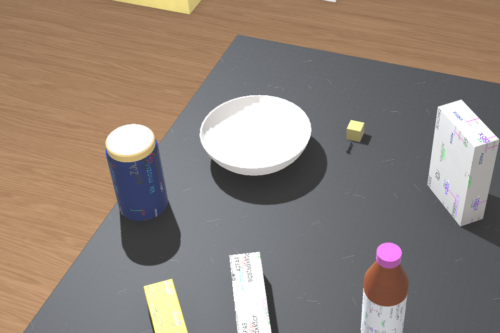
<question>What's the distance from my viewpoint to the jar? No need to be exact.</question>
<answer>Close to 119 centimeters.</answer>
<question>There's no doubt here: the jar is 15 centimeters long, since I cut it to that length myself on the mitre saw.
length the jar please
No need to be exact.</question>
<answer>15 centimeters end to end.</answer>
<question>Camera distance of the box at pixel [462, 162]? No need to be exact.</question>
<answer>That's 112 centimeters.</answer>
